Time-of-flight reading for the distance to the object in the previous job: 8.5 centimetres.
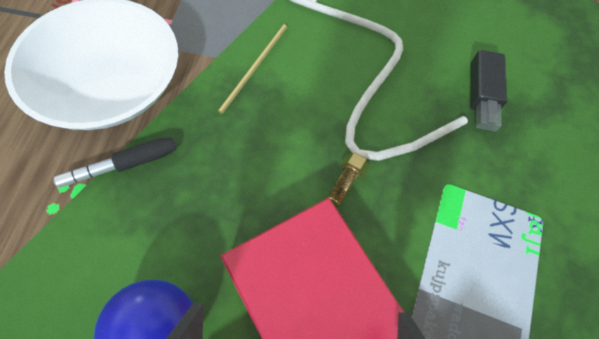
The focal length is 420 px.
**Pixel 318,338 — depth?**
about 16.9 centimetres

